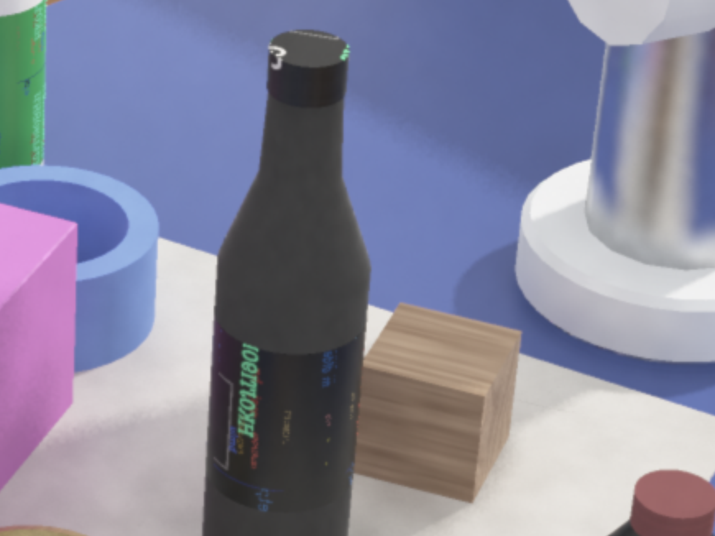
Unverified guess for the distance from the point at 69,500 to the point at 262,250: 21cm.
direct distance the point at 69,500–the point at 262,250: 17.7cm
